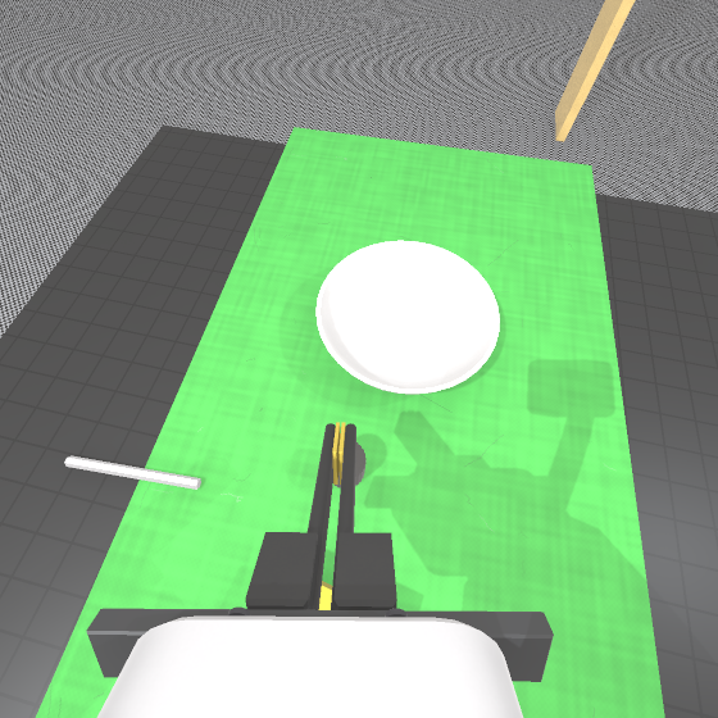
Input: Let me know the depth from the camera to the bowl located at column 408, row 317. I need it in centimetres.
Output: ~28.9 cm.
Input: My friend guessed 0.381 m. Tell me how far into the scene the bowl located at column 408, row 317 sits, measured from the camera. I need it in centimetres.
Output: ~28.9 cm.
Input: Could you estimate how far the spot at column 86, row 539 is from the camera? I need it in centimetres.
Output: ~22.2 cm.
